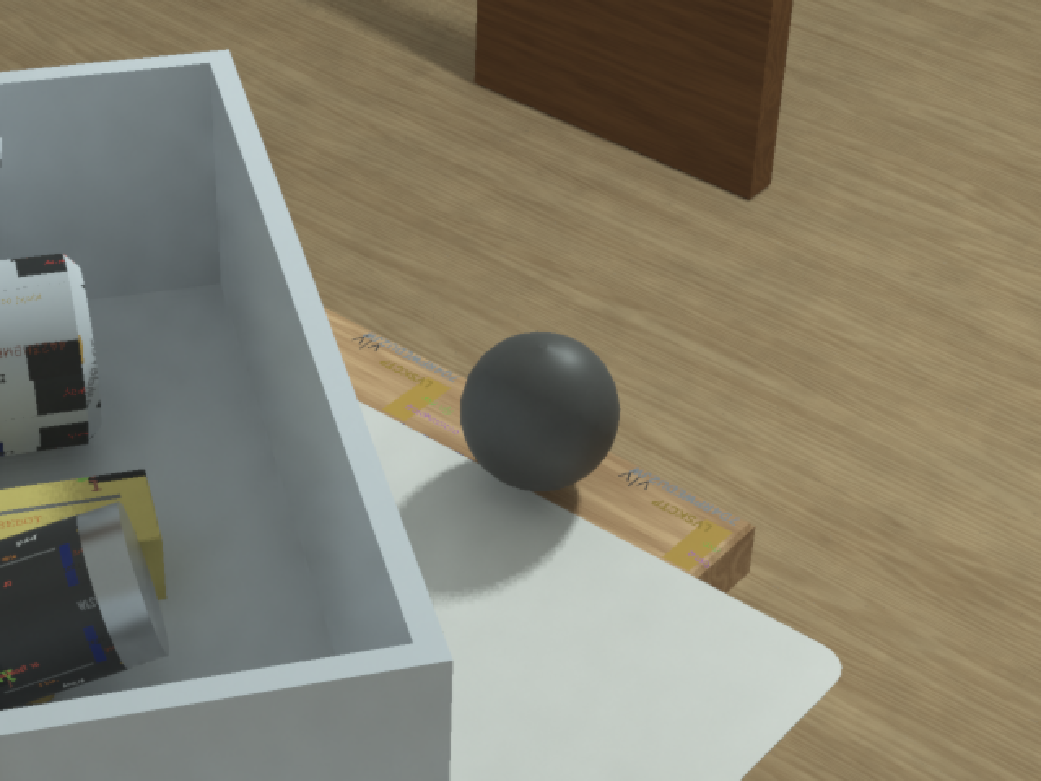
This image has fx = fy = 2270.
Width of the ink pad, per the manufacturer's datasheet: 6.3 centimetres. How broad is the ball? about 6.5 centimetres
